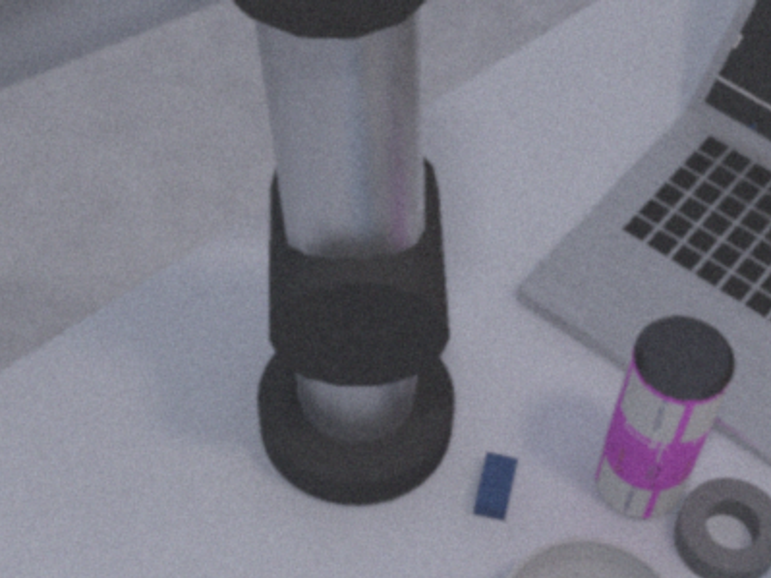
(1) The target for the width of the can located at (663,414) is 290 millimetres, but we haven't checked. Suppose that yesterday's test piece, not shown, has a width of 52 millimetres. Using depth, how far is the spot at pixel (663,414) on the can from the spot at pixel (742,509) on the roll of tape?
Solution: They're about 121 millimetres apart.
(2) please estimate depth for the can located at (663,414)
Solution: The depth is 685 millimetres.
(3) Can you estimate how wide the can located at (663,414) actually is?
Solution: The can located at (663,414): about 50 millimetres.
